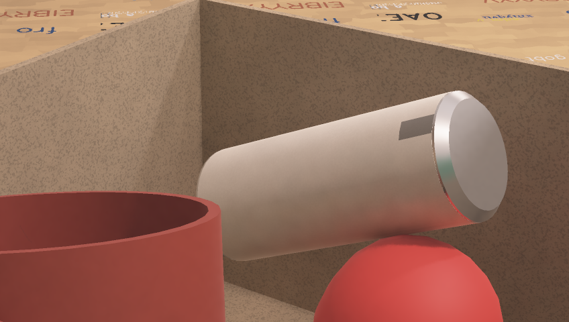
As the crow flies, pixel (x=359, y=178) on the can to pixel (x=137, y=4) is 0.772 m.
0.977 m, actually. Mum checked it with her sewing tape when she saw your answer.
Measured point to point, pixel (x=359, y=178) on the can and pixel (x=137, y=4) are 0.977 m apart.
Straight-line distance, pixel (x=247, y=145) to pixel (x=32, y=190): 0.127 m.
